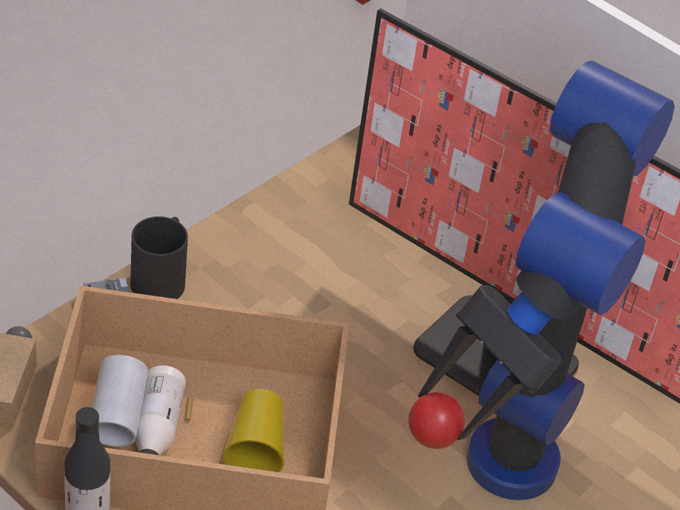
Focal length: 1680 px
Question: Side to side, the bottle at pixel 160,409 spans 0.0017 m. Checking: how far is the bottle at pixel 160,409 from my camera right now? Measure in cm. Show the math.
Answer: 0.0017 m can't be right, so I'll go by the picture.
Physical size ≈ 5.5 cm
Edge pixels: (141, 406), (179, 414)
Size in the image = √((179 - 141)² + (414 - 406)²) = 39 px
Depth = focal length × physical size / size in the image = 1680 × 5.5 / 39 = 236.9 cm
